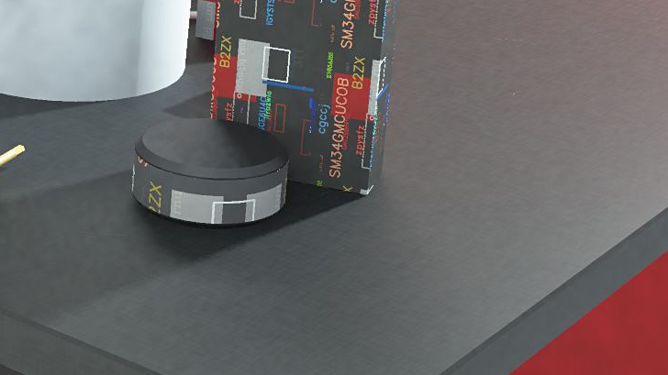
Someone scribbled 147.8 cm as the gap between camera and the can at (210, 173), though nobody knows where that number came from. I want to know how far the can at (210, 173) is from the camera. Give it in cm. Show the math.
Real size ≈ 8.3 cm
Endpoints: (133, 167), (286, 179)
Apparent size = √((286 − 133)² + (179 − 167)²) = 153 px
Focal length ≈ 1810 px
Distance = focal length × real size / apparent size = 1810 × 8.3 / 153 = 98.2 cm
